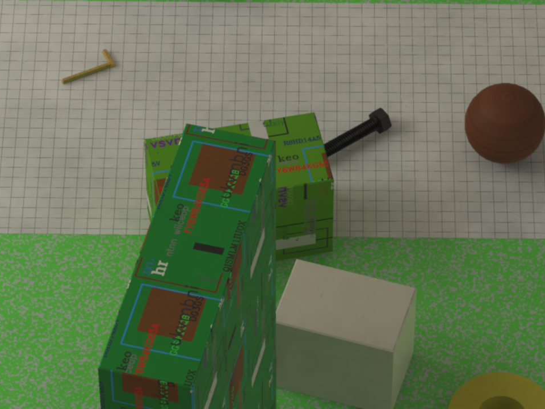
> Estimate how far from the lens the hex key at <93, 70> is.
7.7 feet from the camera.
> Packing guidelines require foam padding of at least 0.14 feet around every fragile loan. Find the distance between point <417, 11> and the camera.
7.8 feet from the camera.
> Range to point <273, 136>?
7.2 feet from the camera.
